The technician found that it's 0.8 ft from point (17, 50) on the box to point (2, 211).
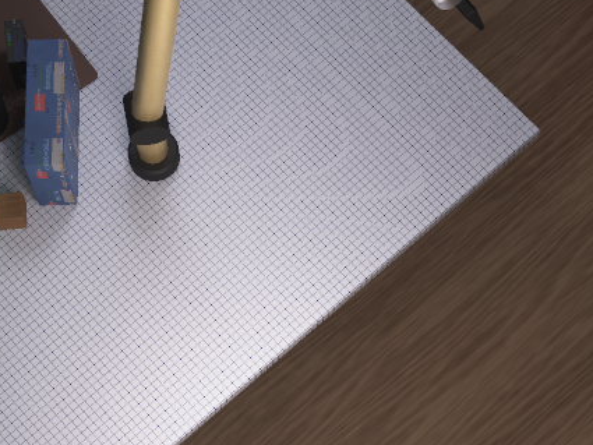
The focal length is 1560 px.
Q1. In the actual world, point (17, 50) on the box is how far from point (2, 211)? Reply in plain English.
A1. 0.8 ft, as you mentioned.

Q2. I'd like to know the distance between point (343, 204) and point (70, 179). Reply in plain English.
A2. I get 1.3 ft.

